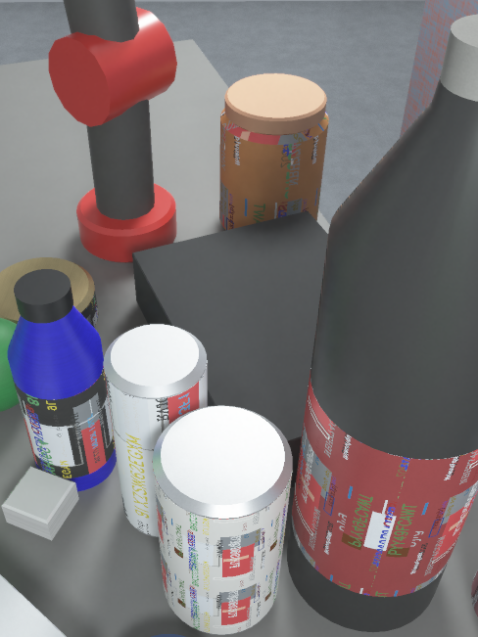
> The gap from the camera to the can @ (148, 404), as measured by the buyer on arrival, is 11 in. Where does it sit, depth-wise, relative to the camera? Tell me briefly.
That's 11 in.
